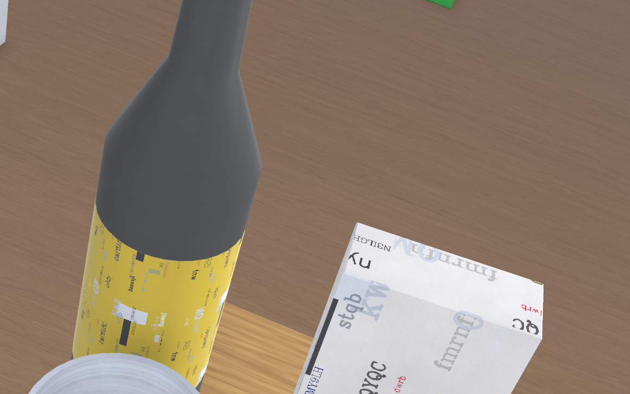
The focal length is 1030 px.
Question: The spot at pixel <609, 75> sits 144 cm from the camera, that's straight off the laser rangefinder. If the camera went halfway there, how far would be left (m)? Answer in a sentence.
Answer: That would be 0.72 m.

